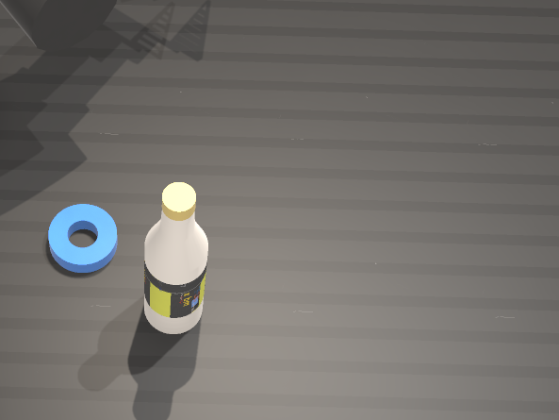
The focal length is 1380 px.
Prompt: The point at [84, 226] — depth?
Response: 145 cm.

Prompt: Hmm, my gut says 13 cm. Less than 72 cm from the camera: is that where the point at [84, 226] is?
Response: No.

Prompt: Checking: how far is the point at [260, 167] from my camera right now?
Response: 151 cm.

